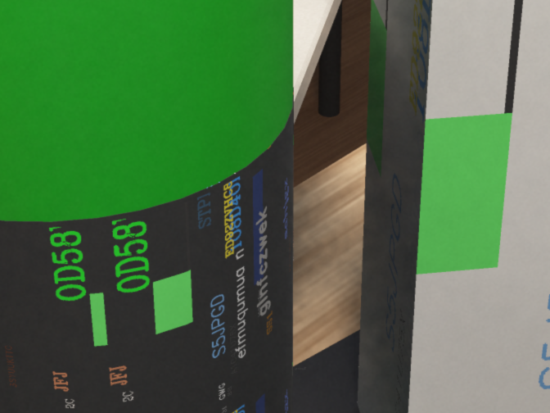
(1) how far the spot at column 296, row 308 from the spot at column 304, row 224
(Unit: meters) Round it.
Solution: About 0.05m, straight-line.
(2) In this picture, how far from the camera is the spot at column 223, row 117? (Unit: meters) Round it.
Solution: Its depth is about 0.27m.
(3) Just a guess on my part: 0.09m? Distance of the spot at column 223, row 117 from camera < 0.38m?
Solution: Yes
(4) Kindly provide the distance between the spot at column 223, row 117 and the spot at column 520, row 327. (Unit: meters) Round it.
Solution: It's about 0.13m.
